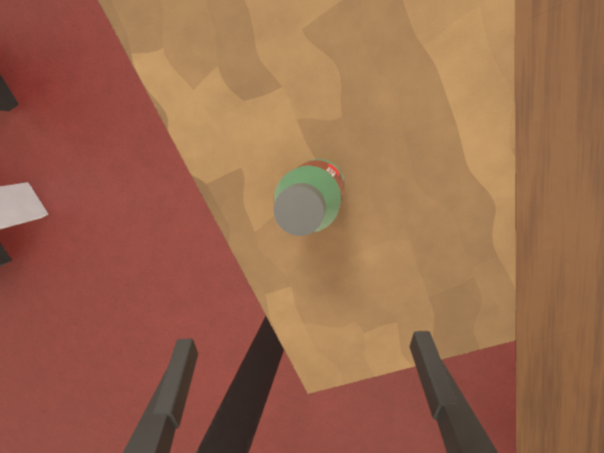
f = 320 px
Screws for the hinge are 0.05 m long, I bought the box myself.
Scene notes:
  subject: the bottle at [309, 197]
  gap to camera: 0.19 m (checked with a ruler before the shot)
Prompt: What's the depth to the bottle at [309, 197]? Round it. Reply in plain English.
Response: That's 0.19 m.

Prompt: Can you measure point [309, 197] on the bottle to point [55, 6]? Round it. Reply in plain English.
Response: I get 1.52 m.

